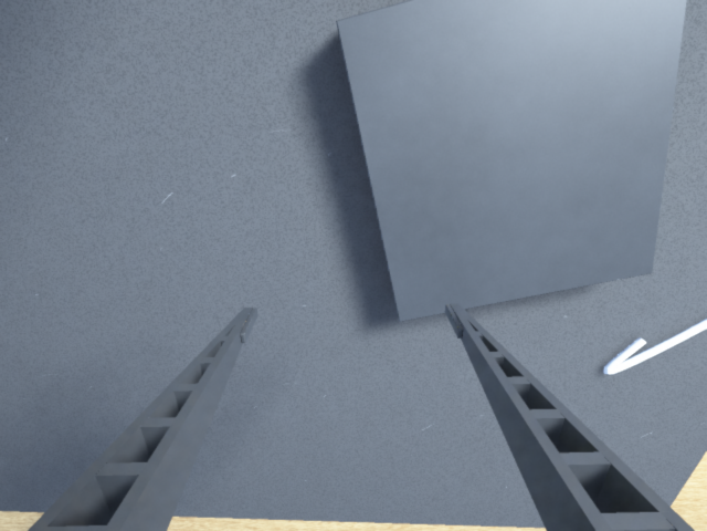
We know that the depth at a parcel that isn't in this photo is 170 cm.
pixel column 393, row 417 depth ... 37.7 cm
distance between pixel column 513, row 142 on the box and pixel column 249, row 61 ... 18.6 cm
